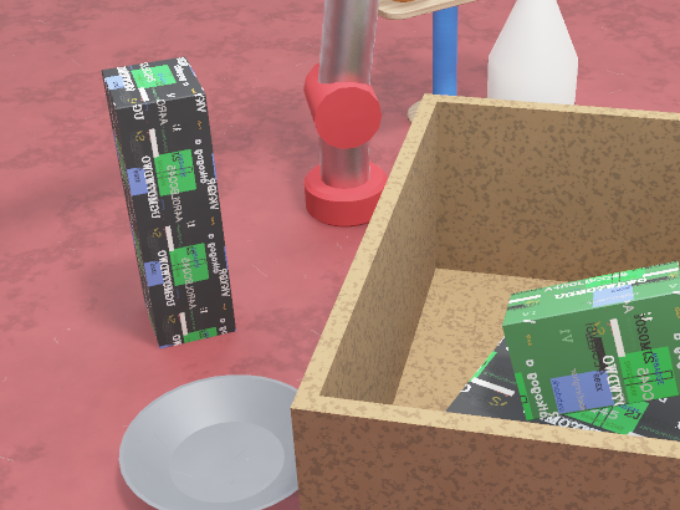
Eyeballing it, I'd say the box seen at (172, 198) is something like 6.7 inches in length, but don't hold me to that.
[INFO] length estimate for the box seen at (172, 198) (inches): 9.1
